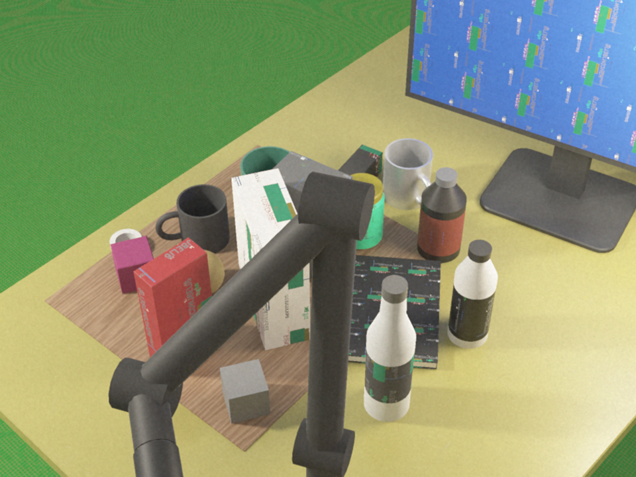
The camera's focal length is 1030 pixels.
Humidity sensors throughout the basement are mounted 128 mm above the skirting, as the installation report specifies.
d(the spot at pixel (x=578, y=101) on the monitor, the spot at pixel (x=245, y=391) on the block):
641 mm
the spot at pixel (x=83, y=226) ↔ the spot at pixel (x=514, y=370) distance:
1794 mm
